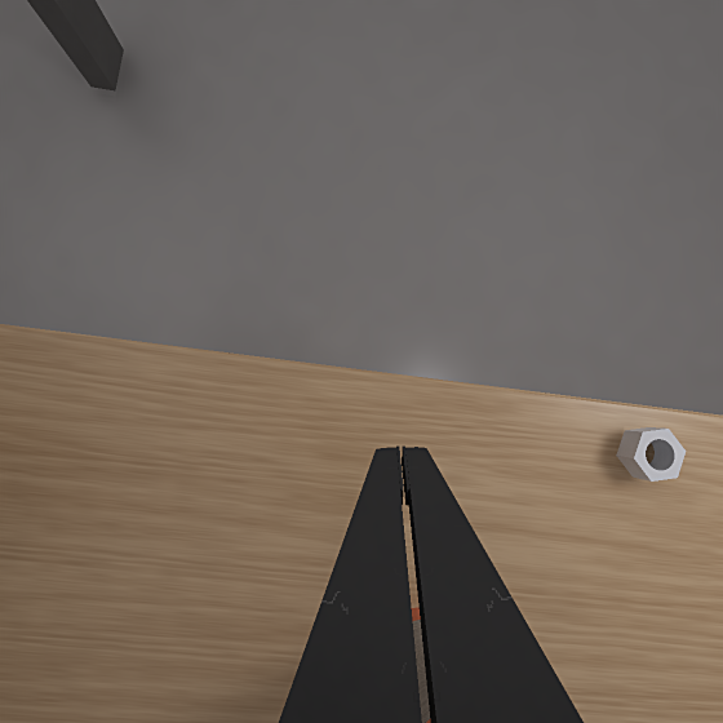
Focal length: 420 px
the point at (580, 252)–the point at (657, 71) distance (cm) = 68.2
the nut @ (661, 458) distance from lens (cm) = 28.3
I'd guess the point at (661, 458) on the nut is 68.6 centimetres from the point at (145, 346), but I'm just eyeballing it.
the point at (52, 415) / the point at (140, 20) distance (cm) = 147.5
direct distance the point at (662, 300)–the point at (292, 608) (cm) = 143
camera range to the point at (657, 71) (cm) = 134.5
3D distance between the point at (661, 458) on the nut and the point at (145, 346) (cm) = 35.2
